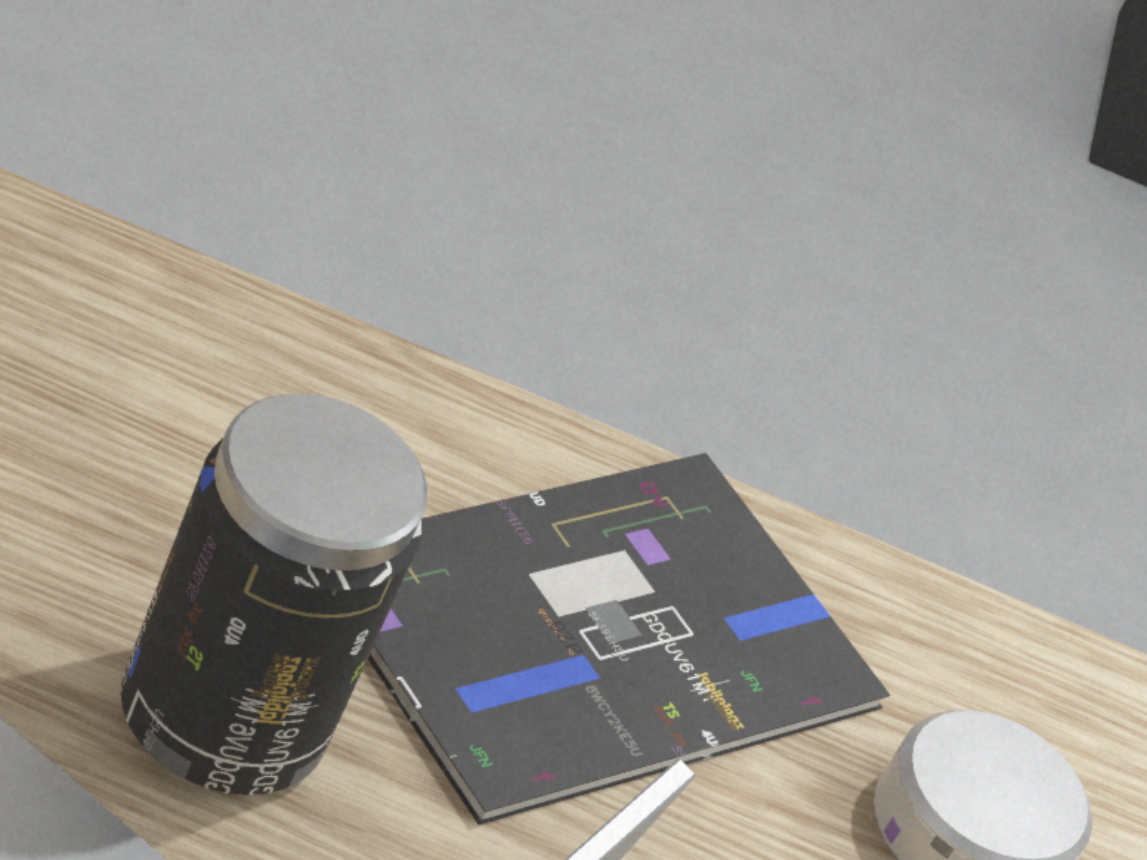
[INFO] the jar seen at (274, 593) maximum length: 0.5 feet.
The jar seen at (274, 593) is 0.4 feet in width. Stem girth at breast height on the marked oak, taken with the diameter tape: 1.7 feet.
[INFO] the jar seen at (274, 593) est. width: 0.4 feet.
